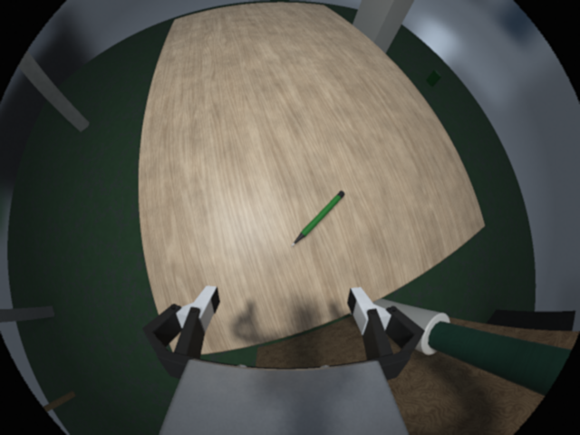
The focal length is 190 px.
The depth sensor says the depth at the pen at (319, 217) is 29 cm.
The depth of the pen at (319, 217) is 29 cm.
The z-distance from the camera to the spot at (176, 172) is 29.2 cm.
